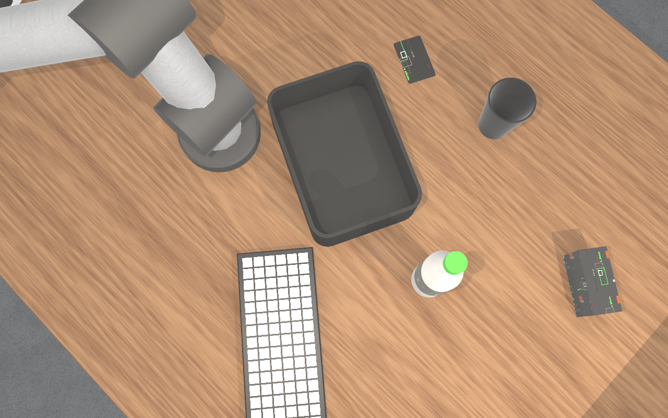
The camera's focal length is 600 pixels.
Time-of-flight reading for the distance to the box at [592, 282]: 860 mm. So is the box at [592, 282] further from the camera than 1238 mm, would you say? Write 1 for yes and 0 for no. 0
